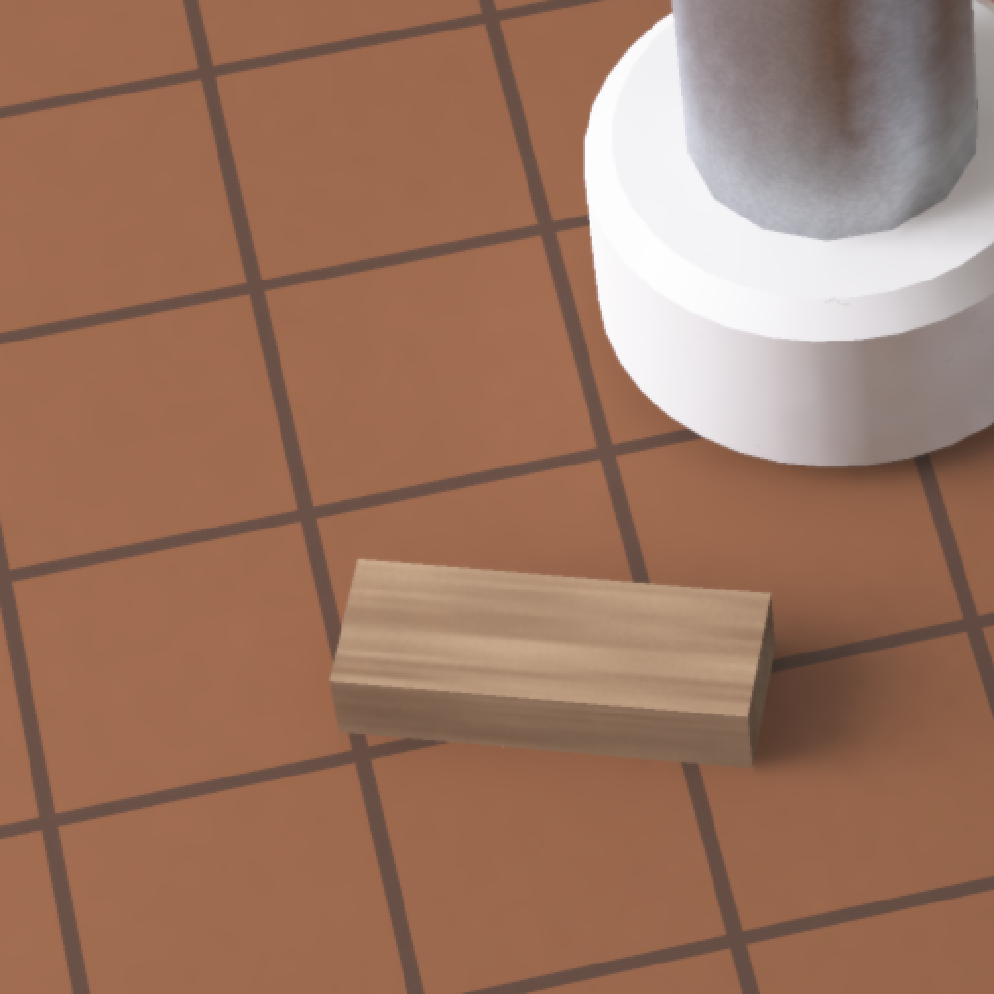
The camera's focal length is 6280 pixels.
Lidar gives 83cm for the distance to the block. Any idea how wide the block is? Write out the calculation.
Distance from the camera ≈ 83.0 cm, as given
Edge pixels: (544, 748), (559, 577)
Size in the image = √((559 - 544)² + (748 - 577)²) = 172 px
Real size = distance from the camera × size in the image / focal length = 83.0 × 172 / 6280 = 2.3 cm
